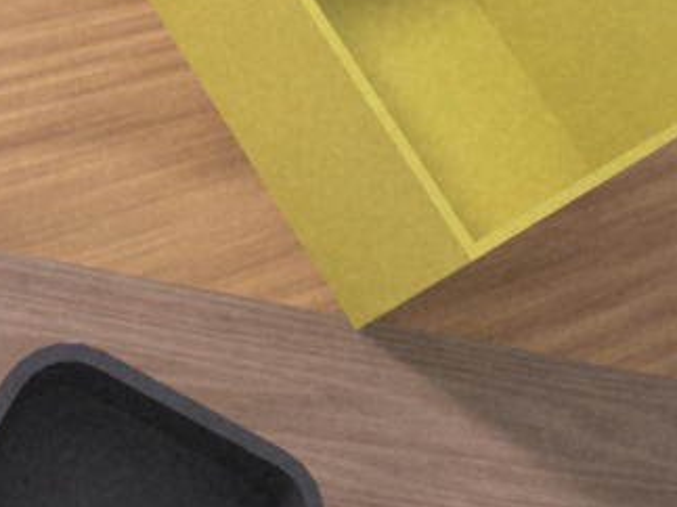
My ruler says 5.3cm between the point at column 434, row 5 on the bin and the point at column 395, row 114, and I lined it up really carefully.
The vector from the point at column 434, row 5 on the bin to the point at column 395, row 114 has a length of 5.3cm.
